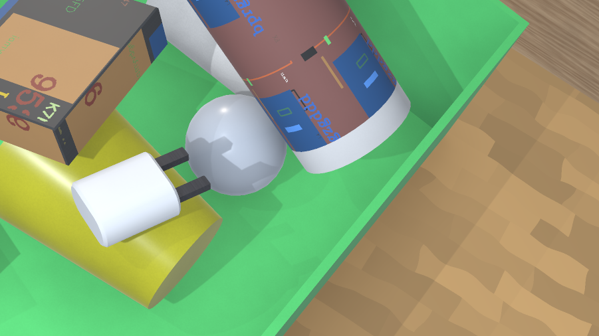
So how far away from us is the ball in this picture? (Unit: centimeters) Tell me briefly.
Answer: Close to 64.5 cm.
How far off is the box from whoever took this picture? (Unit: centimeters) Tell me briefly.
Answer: About 56.1 cm.
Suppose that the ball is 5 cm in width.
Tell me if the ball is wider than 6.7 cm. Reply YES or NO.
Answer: NO
